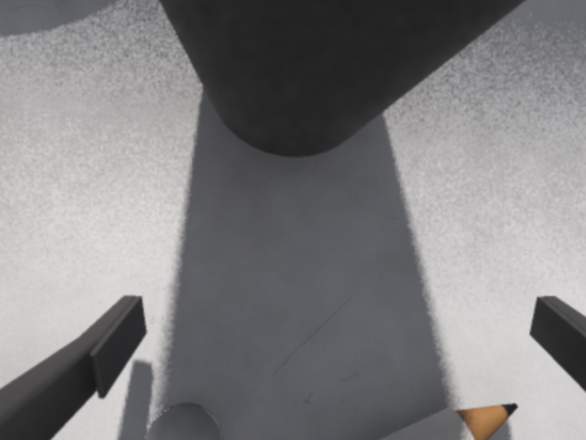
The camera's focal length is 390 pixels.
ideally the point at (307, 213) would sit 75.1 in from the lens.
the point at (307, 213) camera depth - 5.1 in
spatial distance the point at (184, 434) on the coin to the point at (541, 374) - 4.5 in
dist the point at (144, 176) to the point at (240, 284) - 1.8 in
